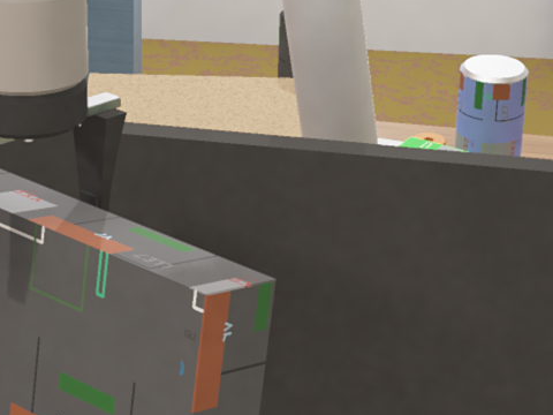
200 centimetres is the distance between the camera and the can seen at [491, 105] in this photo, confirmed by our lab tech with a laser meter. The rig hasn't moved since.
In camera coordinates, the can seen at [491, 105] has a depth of 200 centimetres.
